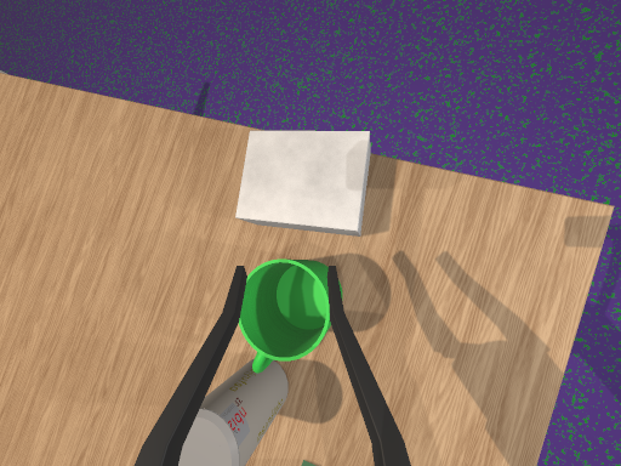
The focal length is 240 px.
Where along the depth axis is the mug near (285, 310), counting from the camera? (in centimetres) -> The range from the camera to the mug near (285, 310) is 30.9 cm.
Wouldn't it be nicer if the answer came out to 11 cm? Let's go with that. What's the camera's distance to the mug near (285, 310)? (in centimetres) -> Relative to the camera, the mug near (285, 310) sits at a depth of 30.9 cm.
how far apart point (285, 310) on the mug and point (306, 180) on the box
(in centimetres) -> Measured point to point, point (285, 310) on the mug and point (306, 180) on the box are 16.5 cm apart.
